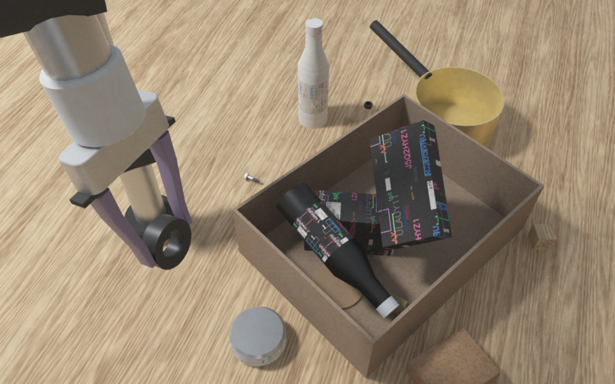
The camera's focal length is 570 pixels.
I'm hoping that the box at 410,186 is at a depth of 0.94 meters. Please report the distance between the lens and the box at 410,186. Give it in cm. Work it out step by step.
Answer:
True size: about 18.1 cm
Edges: (399, 128), (417, 244)
Size in the image = sqrt((417 - 399)^2 + (244 - 128)^2) = 117 px
Depth = focal length * true size / size in the image = 570 * 18.1 / 117 = 88.2 cm
